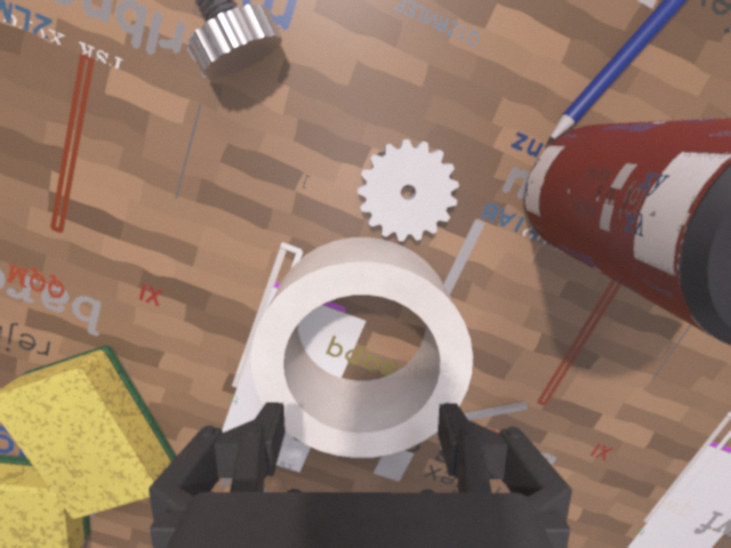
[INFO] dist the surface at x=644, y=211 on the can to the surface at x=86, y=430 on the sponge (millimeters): 284
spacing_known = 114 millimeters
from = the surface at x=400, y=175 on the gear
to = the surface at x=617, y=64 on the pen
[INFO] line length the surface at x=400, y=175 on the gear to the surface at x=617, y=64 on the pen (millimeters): 114
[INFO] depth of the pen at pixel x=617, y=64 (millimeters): 199
